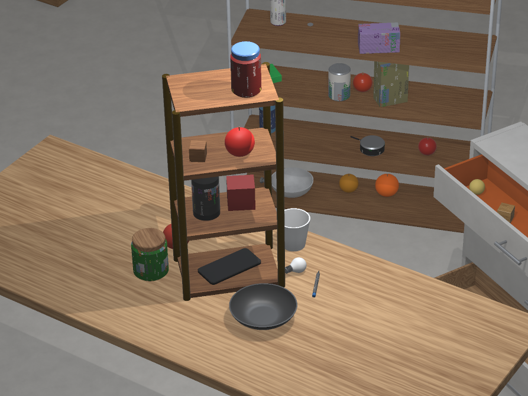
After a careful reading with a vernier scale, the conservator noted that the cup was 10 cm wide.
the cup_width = 10 cm
